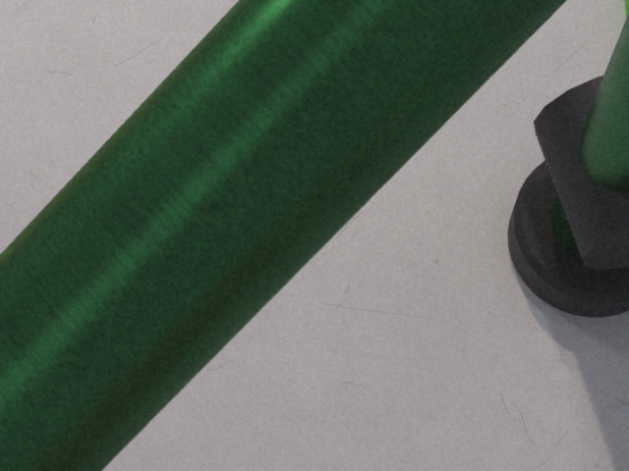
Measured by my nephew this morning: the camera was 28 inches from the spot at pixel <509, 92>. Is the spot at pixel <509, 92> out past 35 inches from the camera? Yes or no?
no
